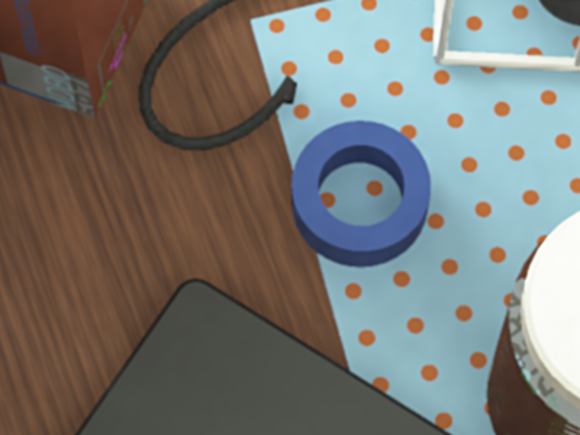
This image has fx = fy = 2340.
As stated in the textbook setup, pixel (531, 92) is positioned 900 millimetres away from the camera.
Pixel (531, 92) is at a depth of 900 millimetres.
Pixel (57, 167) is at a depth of 890 millimetres.
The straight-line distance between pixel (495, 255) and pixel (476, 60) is 77 millimetres.
